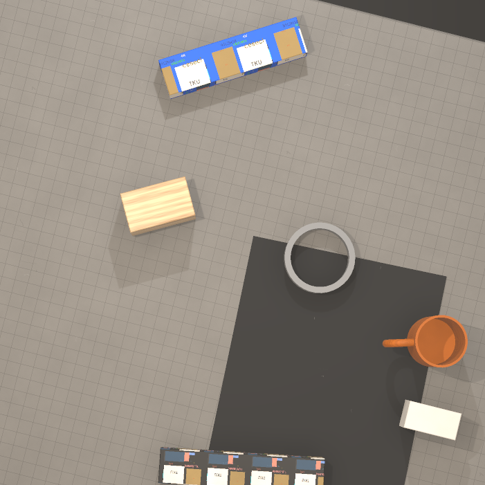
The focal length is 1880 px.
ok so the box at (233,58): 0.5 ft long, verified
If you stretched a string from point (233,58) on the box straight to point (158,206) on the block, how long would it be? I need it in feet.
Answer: around 0.6 ft
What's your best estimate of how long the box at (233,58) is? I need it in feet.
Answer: 0.5 ft
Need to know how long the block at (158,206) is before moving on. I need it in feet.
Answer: around 0.2 ft
